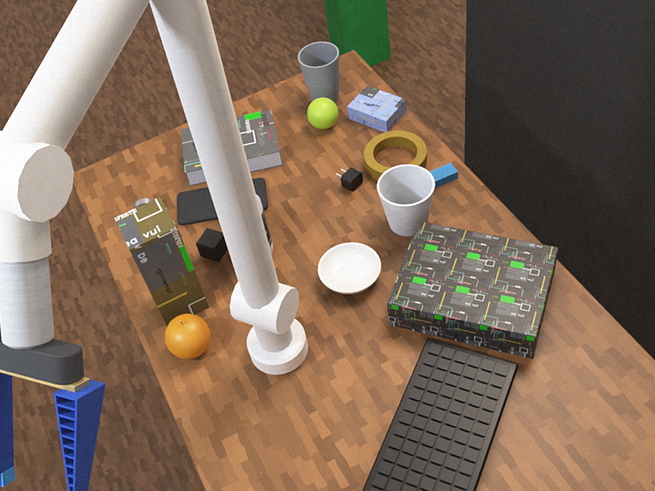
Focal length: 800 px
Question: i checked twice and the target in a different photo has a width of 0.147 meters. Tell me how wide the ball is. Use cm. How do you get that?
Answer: Distance ~ 144.4 cm
Endpoints: (307, 113), (338, 113)
Size in pixels = 338 - 307 = 31 px
Physical size = distance * size in pixels / focal length = 144.4 * 31 / 800 = 5.6 cm
